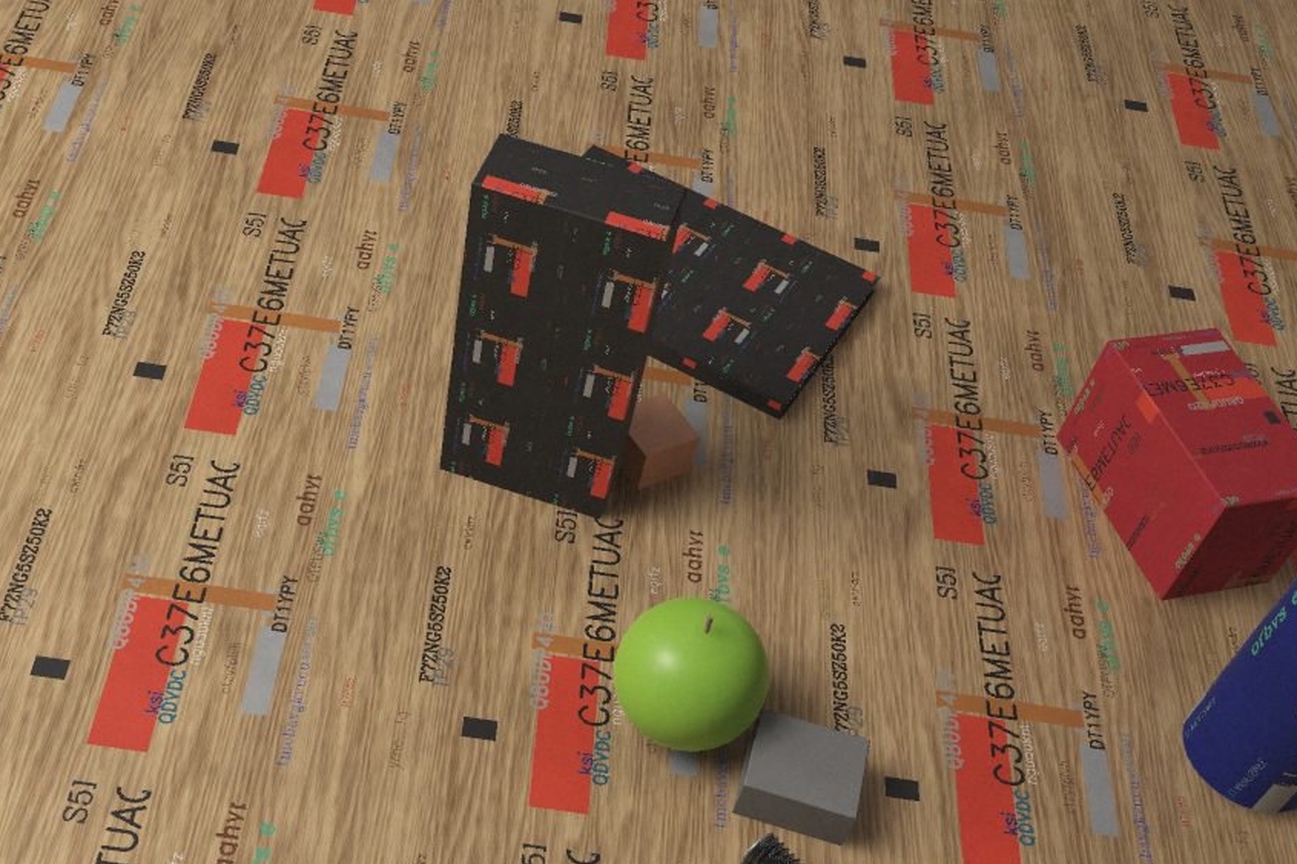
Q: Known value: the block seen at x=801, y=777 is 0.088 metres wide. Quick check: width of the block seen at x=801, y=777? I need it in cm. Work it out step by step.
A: Real size = 8.8 cm (from the question)
So the width is 8.8 cm.
